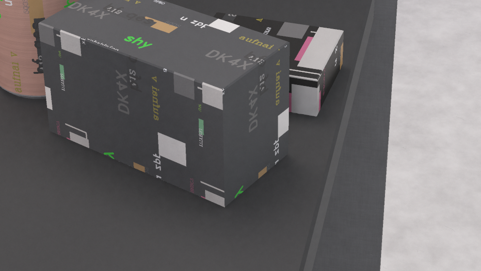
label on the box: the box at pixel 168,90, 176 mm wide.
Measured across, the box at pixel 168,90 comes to 176 mm.
